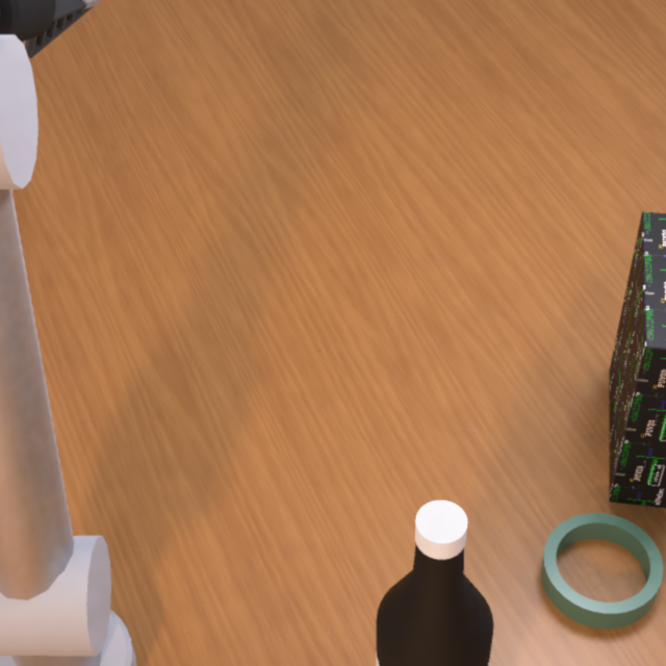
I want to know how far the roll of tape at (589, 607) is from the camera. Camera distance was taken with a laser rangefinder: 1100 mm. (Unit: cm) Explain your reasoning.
Distance = 110.0 cm (your figure)
So the depth is 110.0 cm.
